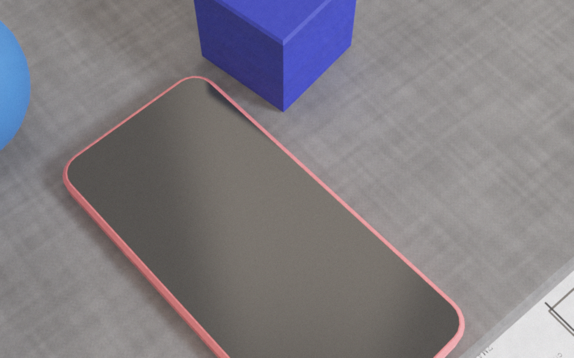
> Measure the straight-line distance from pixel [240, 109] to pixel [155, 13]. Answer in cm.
6.7 centimeters
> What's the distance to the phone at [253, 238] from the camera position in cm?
27.1 centimeters
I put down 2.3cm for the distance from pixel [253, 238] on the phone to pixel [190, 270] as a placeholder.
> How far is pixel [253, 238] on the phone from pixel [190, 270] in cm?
2.4 centimeters
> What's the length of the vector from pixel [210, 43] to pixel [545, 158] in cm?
13.8 centimeters
